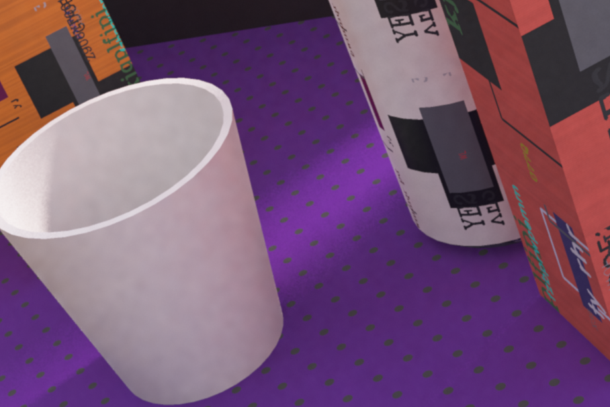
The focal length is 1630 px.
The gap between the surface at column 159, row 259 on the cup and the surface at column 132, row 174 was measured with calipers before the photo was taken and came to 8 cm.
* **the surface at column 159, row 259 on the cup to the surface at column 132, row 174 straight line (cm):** 8
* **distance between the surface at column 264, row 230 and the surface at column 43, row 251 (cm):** 14
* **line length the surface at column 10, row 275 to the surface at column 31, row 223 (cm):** 12
